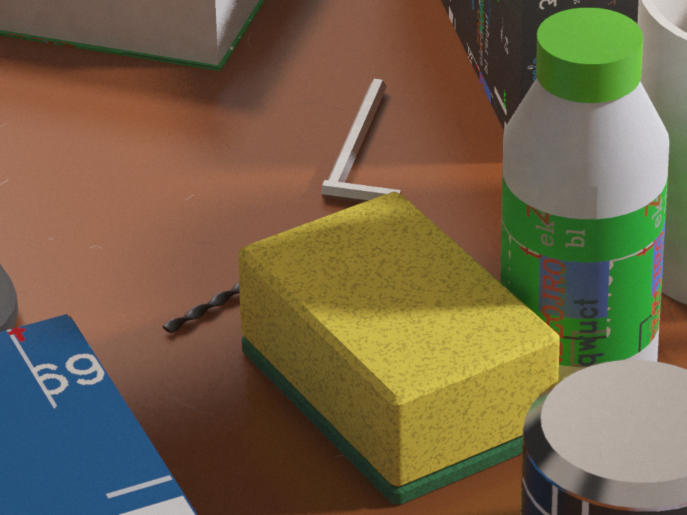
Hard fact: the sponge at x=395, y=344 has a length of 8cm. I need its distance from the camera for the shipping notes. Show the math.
Physical span = 8.0 cm, as given
Endpoints: (289, 230), (512, 457)
Apparent span = √((512 - 289)² + (457 - 230)²) = 318 px
Focal length ≈ 3220 px
Distance from the camera = focal length × physical span / apparent span = 3220 × 8.0 / 318 = 81.0 cm
